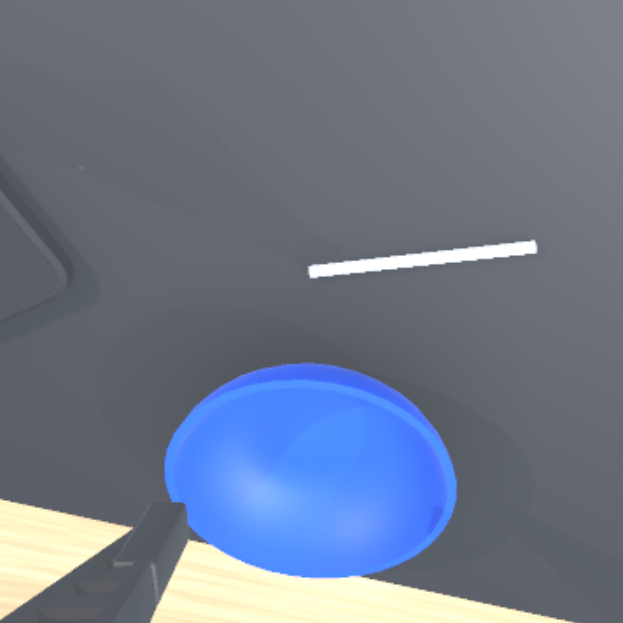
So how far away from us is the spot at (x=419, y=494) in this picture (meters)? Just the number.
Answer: 0.22
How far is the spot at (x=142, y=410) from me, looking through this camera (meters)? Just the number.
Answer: 0.235
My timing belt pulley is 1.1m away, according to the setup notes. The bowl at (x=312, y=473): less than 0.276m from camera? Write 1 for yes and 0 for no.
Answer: 1
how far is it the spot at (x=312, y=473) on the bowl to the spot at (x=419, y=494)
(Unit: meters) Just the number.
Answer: 0.043
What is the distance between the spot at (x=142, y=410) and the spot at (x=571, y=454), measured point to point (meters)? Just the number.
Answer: 0.162
